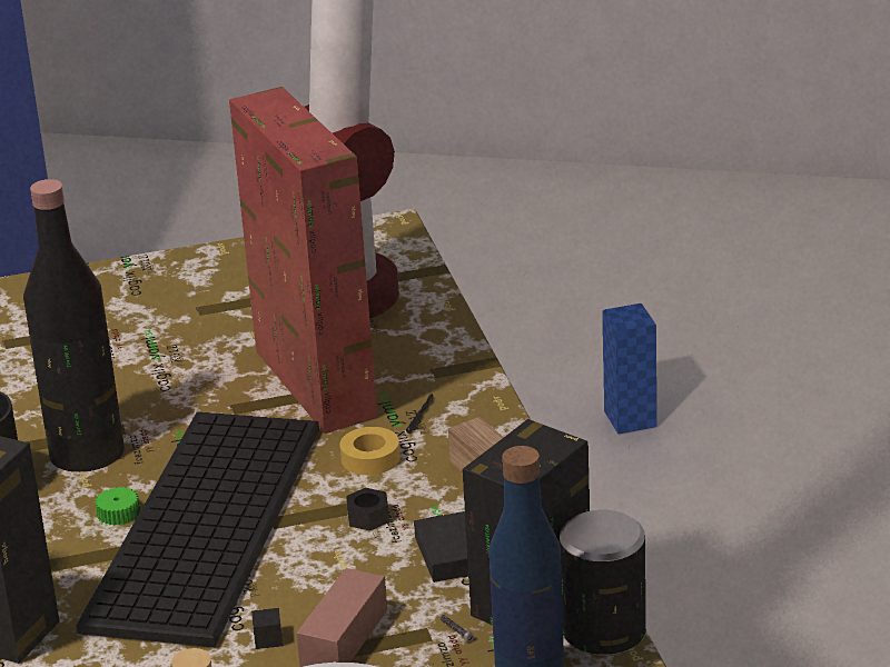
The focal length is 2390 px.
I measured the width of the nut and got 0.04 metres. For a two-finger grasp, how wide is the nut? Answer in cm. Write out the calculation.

True size = 4.0 cm (as stated)
There's nothing to calculate: the width is 4.0 cm.
